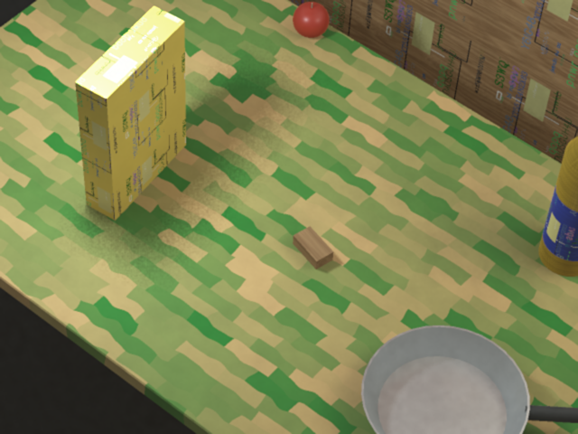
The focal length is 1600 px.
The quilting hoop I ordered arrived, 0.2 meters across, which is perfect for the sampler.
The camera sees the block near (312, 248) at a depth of 2.46 meters.
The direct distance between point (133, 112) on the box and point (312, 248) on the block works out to 0.35 meters.
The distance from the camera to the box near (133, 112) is 2.38 meters.
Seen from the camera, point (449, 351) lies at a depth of 2.36 meters.
